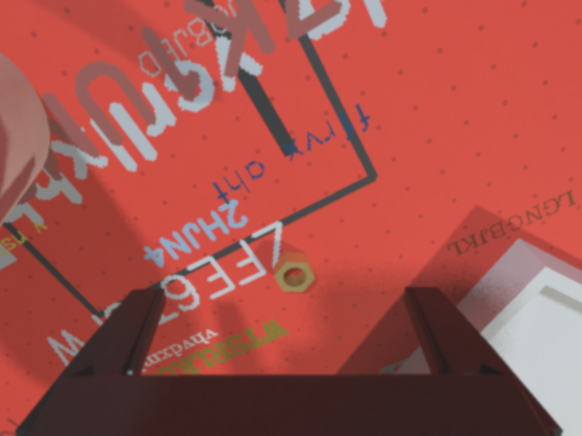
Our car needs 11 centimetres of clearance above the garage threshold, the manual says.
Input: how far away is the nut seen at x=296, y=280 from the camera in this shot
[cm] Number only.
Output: 17
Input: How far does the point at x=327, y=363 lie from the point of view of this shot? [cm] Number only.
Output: 19
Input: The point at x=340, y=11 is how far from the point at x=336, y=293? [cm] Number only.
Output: 10
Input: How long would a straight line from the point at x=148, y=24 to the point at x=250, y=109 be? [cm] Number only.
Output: 4
